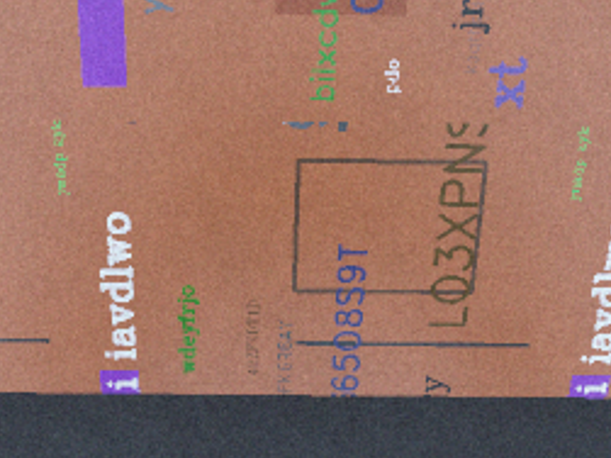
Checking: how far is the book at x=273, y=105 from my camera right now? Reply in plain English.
Maybe 0.143 m.
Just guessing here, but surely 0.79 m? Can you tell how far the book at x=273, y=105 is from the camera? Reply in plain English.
0.143 m from the camera.
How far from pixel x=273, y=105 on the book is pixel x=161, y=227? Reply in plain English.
Around 0.025 m.
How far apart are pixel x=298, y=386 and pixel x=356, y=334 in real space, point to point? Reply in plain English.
Around 0.013 m.
